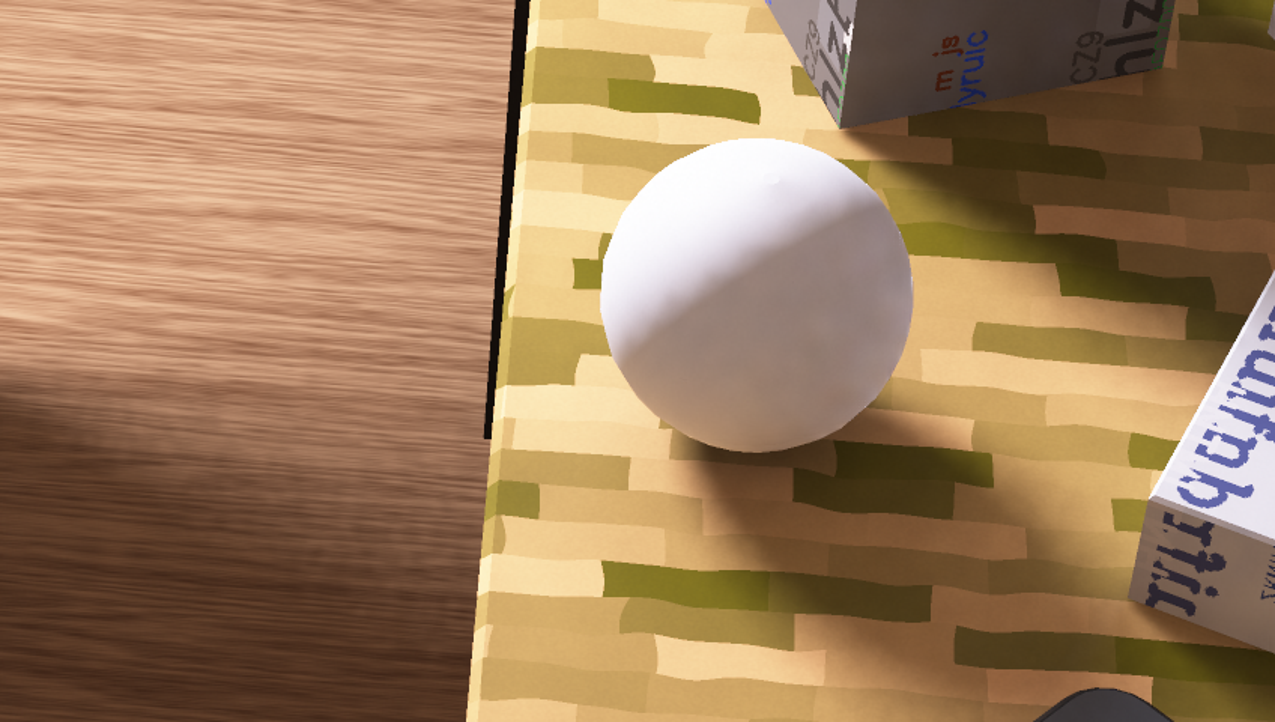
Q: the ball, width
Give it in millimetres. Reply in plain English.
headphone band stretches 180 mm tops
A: The width of the ball is 56 mm.
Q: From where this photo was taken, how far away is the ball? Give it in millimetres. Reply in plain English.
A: The depth of the ball is 848 mm.
